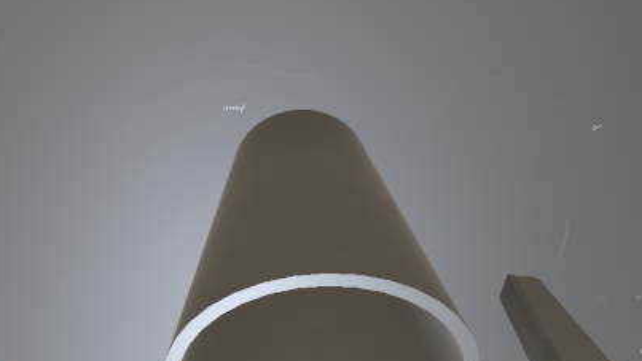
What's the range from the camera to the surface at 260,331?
About 14.6 centimeters.
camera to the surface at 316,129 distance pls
About 15.3 centimeters.
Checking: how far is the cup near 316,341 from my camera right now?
About 14.9 centimeters.
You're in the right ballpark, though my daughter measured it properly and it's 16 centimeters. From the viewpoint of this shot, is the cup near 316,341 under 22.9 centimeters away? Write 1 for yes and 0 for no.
1
